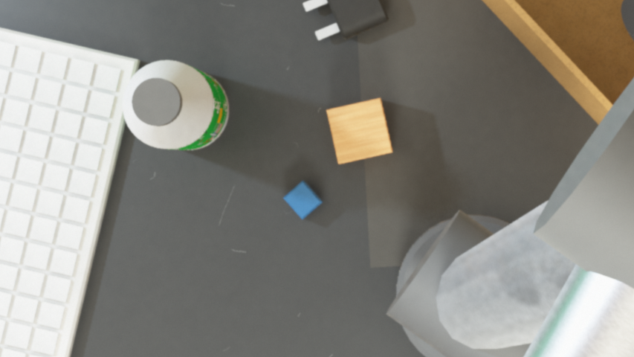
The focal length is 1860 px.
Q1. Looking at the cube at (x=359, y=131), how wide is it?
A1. Roughly 0.04 metres.

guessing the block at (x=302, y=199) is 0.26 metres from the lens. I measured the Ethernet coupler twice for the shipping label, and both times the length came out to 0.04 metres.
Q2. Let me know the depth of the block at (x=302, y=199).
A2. Roughly 1.31 metres.

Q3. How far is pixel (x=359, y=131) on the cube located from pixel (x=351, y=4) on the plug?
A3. Roughly 0.09 metres.

